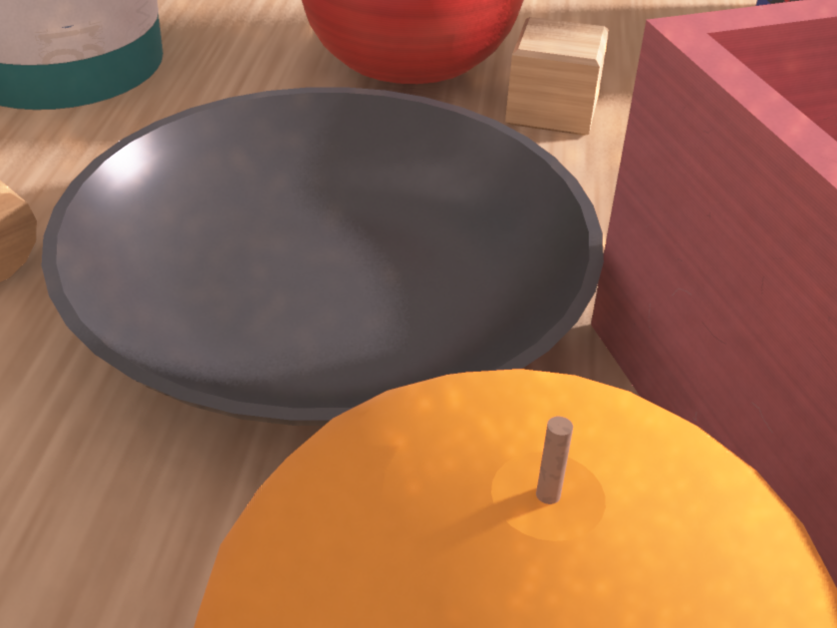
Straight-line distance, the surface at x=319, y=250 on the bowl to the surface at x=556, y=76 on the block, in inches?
~3.6 inches.
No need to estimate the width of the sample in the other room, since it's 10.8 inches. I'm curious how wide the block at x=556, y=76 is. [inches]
~1 inch.
